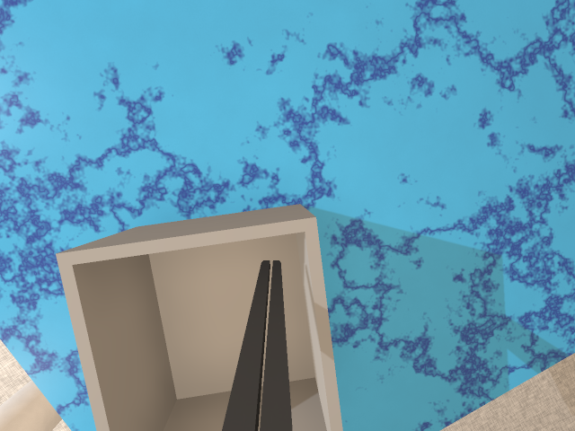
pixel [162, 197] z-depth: 20.6 cm
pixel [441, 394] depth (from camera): 23.3 cm
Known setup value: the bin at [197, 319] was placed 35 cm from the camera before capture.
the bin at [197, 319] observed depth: 35 cm
